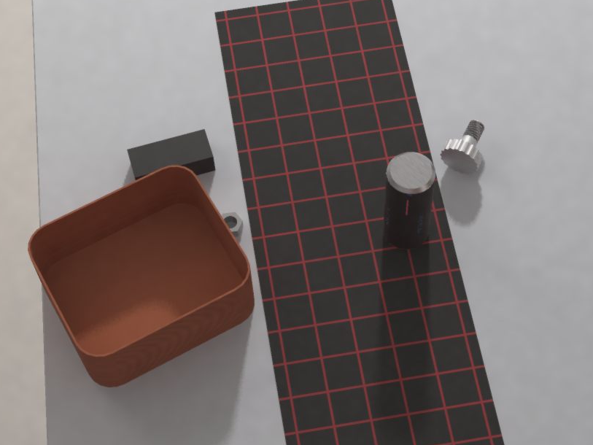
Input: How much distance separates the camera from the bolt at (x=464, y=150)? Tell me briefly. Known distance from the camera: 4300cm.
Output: I think there's been a mix-up: it looks like 151cm, not 4300cm.
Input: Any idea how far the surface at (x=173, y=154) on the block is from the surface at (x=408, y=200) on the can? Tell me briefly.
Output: About 31cm.
